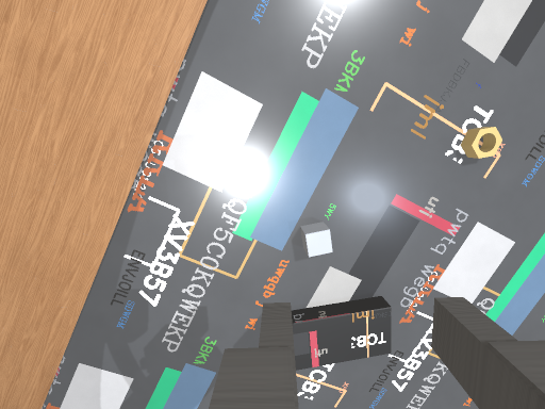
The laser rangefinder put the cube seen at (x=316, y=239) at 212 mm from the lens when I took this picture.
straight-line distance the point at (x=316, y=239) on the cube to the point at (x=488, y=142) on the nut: 159 mm
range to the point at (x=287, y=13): 189 mm
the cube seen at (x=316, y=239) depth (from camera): 212 mm
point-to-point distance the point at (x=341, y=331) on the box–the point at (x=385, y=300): 48 mm
